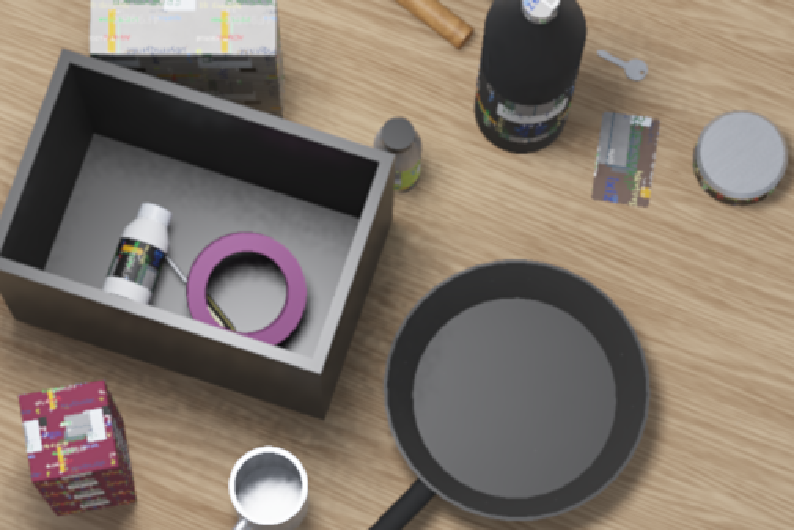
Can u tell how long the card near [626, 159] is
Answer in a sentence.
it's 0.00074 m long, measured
About 0.09 m, going by the photo. Is 0.00074 m a typo?
